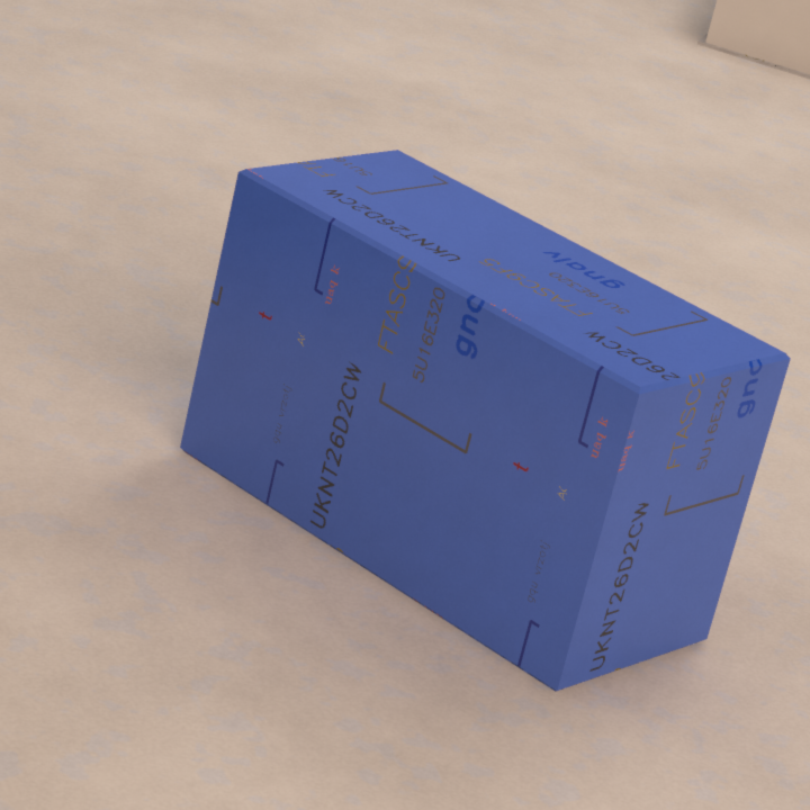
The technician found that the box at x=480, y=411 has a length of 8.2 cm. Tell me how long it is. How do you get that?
True span ≈ 8.2 cm (your figure)
There's nothing to calculate: the length is 8.2 cm.
